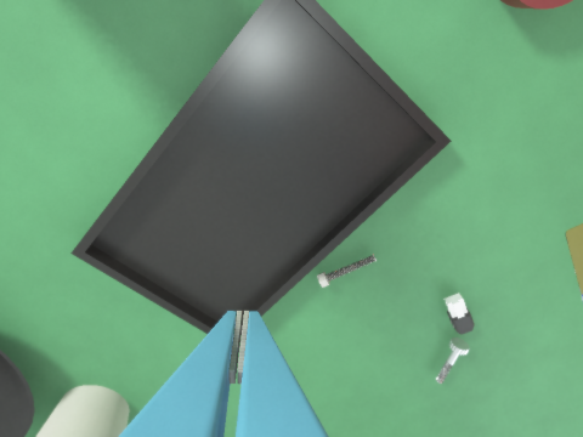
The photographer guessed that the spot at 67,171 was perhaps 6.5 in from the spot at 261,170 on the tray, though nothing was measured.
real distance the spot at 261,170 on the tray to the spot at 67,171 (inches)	4.7
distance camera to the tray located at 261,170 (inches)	10.1
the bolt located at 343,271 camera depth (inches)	11.5
